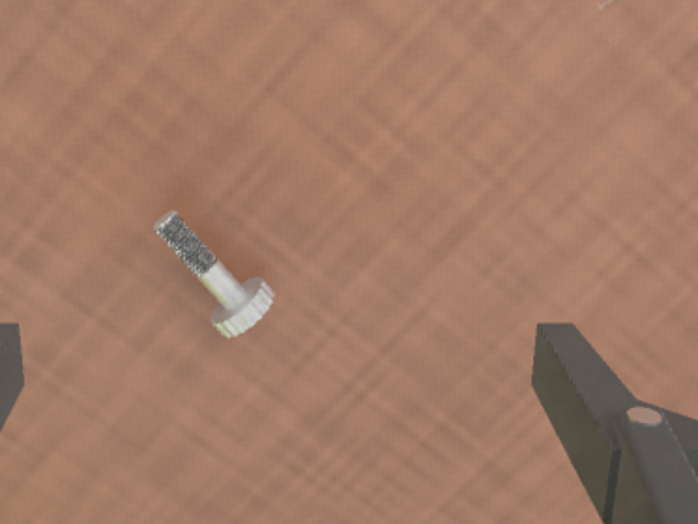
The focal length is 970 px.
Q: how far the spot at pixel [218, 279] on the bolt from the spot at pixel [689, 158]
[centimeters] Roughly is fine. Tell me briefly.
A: ~10 cm
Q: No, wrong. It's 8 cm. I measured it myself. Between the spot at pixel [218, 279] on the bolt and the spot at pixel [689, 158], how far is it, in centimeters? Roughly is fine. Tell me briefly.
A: It's 8 cm.
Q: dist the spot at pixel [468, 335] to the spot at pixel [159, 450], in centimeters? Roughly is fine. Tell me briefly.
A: I get 6 cm.
